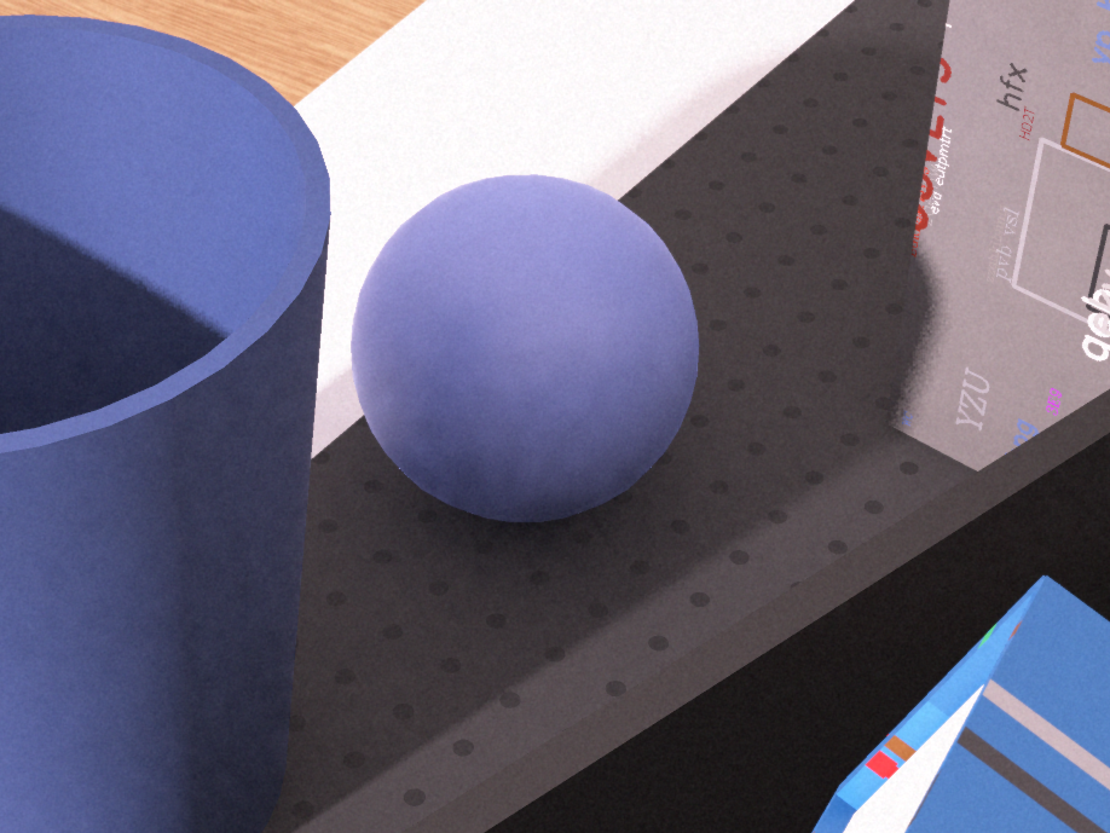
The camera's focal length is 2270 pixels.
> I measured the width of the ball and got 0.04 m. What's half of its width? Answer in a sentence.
Going by the figure you gave, it's 0.02 m.
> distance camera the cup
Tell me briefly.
0.187 m.
